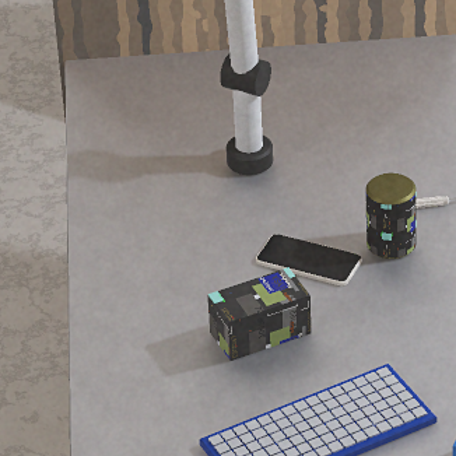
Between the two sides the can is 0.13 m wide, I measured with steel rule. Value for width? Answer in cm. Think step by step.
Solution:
True size ≈ 13.0 cm (given)
No estimate is needed, so the answer is 13.0 cm.
